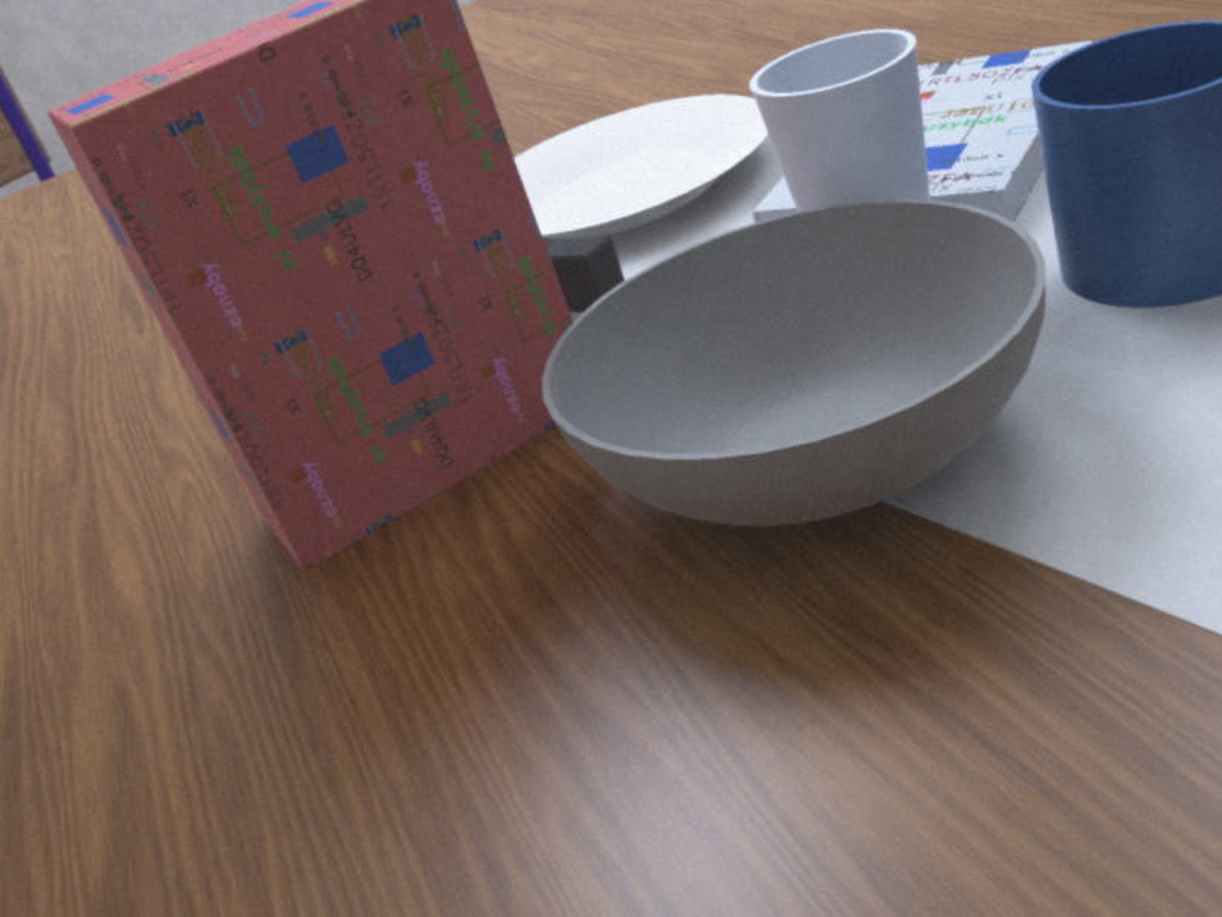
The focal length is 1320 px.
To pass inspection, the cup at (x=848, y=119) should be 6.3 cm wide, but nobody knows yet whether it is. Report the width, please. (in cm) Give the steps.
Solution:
Distance from the camera ~ 57.1 cm
Endpoints: (766, 127), (921, 113)
Size in pixels = sqrt((921 - 766)**2 + (127 - 113)**2) = 156 px
True size = distance from the camera * size in pixels / focal length = 57.1 * 156 / 1320 = 6.7 cm
